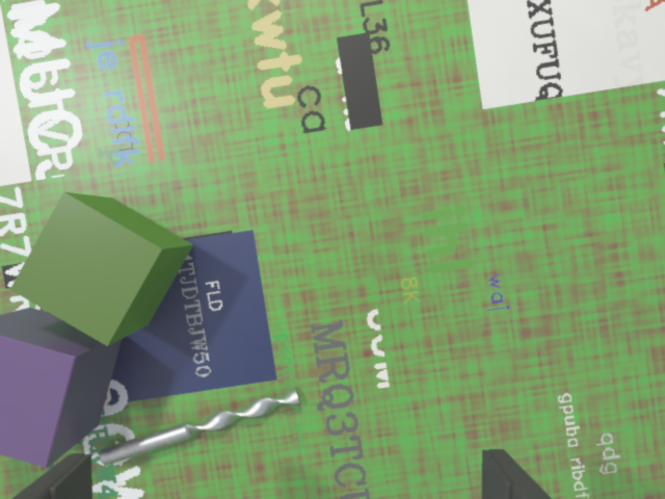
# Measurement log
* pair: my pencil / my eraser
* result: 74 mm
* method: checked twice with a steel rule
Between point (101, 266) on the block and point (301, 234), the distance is 73 mm.
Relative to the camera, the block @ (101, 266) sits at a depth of 173 mm.
